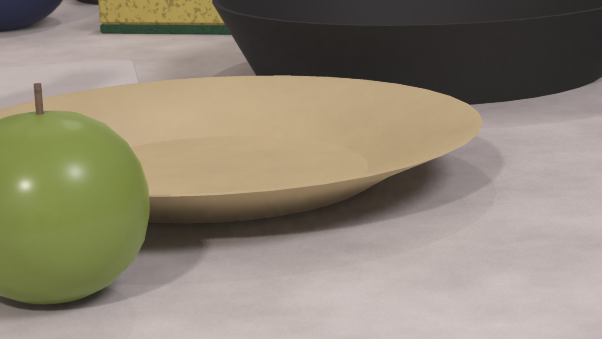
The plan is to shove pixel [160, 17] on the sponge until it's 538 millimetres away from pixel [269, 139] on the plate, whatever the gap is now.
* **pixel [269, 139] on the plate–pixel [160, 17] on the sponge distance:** 349 millimetres
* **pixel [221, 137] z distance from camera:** 770 millimetres
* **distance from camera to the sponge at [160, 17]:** 1093 millimetres
